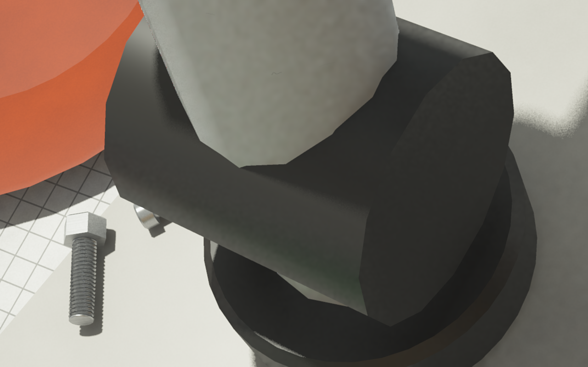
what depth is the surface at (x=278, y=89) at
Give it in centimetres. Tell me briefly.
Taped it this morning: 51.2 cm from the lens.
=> The stated value is 51.2 cm.
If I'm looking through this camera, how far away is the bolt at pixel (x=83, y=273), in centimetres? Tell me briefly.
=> The camera is 72.5 cm from the bolt at pixel (x=83, y=273).
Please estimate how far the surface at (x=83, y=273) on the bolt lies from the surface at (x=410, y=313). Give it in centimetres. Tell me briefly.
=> I get 19.6 cm.
